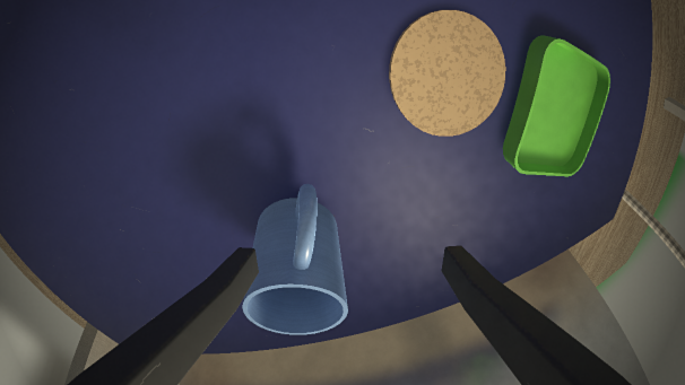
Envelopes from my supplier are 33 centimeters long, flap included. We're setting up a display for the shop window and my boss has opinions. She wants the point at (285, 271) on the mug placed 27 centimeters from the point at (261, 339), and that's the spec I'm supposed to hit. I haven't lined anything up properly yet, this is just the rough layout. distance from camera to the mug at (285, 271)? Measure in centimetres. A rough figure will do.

14

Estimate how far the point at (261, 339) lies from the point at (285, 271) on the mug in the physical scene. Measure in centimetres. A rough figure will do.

28

